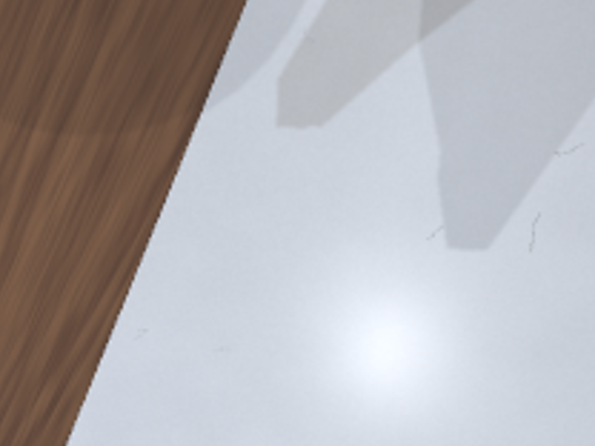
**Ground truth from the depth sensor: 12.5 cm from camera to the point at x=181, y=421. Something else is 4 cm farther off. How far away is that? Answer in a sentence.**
That would be 16.5 cm.

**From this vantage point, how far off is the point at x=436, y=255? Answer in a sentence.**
That's 11.8 cm.

